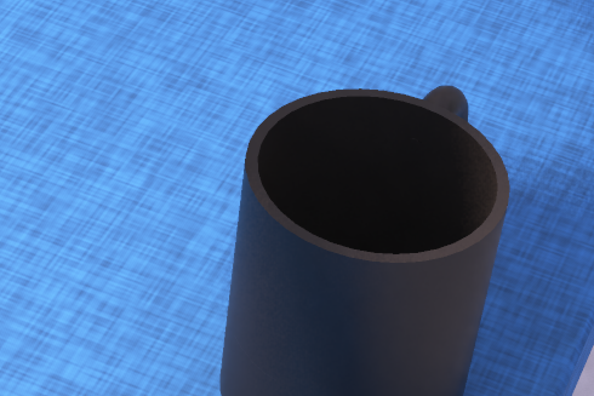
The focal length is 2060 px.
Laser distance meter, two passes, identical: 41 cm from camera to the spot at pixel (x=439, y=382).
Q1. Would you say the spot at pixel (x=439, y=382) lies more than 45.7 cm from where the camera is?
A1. no

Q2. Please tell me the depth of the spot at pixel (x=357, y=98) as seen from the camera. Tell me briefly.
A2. 41.7 cm.

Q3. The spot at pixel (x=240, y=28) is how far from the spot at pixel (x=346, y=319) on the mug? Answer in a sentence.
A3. I get 16 cm.

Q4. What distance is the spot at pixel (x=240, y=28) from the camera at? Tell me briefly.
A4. 53.4 cm.

